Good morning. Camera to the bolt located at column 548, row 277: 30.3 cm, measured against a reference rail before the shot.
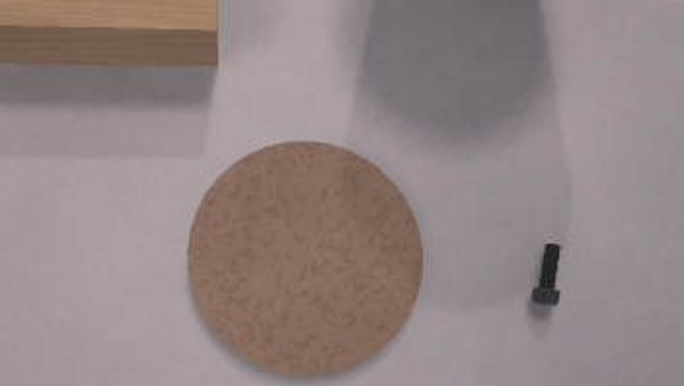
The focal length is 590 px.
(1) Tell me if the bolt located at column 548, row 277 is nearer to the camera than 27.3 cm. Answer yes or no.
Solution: No
